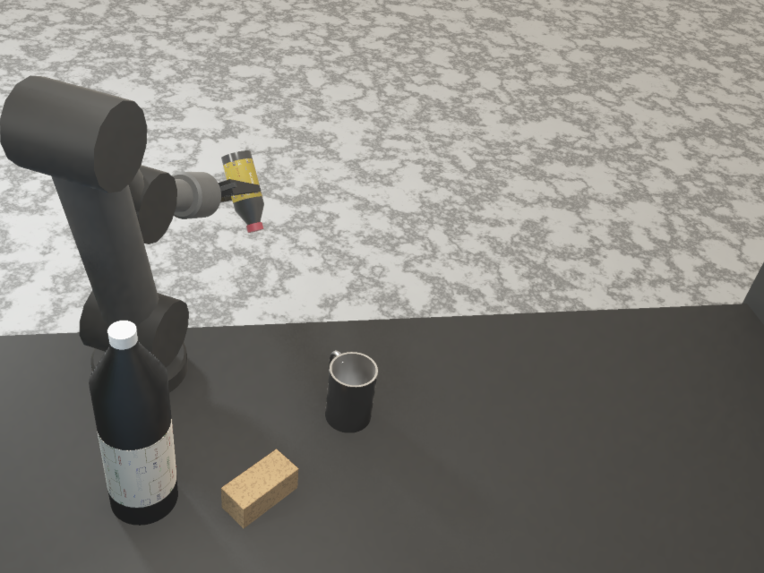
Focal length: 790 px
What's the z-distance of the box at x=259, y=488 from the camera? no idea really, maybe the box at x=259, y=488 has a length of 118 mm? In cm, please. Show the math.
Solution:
Real size ≈ 10.5 cm
Opposite edges: (227, 511), (292, 463)
Size in the image = sqrt((292 - 227)^2 + (511 - 463)^2) = 81 px
Distance from the camera = focal length * real size / size in the image = 790 * 10.5 / 81 = 102.4 cm
